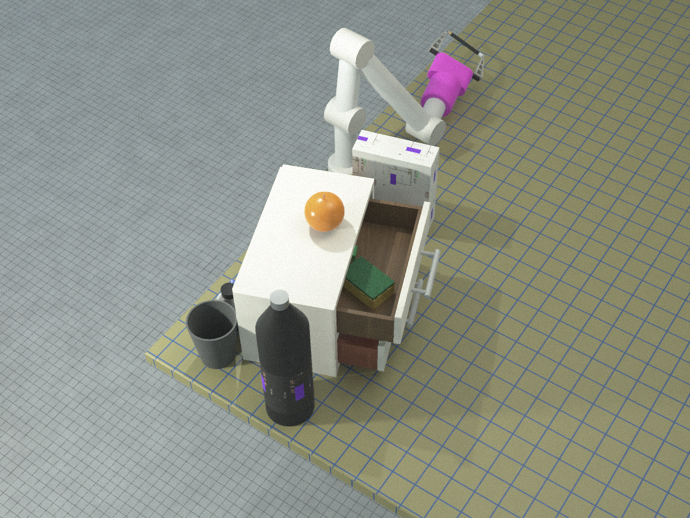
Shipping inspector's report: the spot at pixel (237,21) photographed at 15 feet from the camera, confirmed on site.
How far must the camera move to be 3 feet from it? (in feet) 12 feet.
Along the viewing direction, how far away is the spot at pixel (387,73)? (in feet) Approximately 7.9 feet.
